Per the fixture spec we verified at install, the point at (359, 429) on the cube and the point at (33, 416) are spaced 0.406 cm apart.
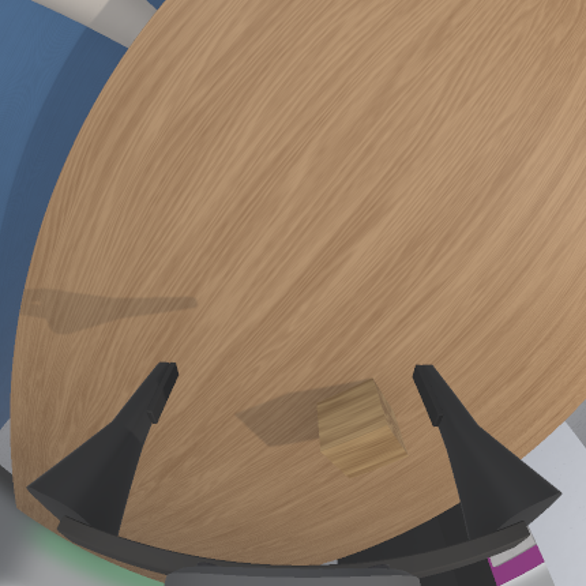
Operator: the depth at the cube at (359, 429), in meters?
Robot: approx. 0.207 meters
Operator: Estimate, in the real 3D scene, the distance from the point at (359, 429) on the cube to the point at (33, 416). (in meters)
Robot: 0.406 cm can't be right. It looks like about 0.406 meters.
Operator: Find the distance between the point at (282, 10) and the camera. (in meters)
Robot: approx. 0.131 meters
